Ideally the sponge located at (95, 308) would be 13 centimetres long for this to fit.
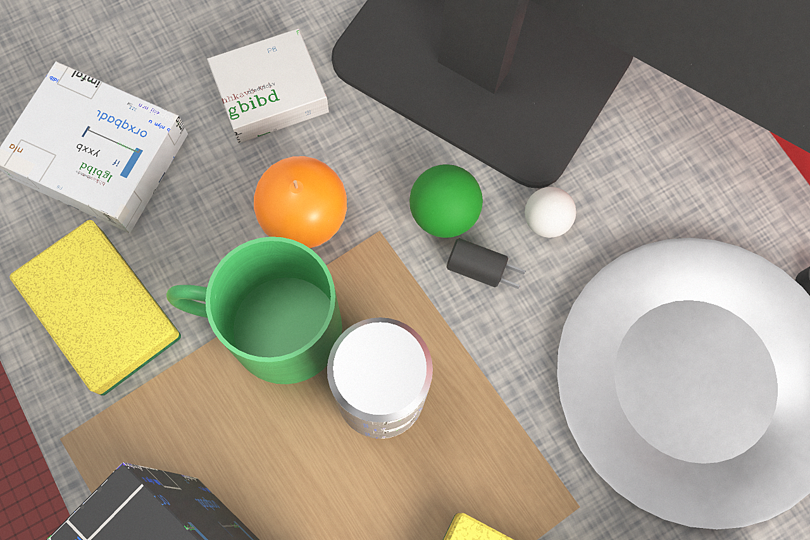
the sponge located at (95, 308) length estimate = 12 centimetres
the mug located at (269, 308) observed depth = 66 centimetres
